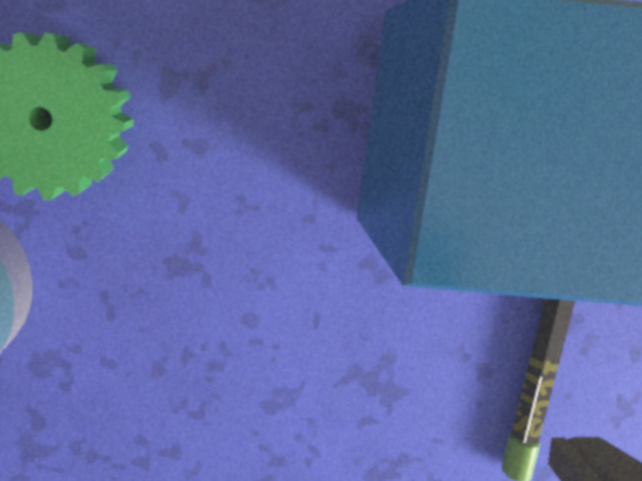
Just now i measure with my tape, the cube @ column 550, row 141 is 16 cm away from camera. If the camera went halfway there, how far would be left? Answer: That would be 8 cm.
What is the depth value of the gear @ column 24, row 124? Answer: It's 19.9 cm away.
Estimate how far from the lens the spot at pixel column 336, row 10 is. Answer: The depth is 21.8 cm.
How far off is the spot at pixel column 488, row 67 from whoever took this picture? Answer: That's 15.3 cm.
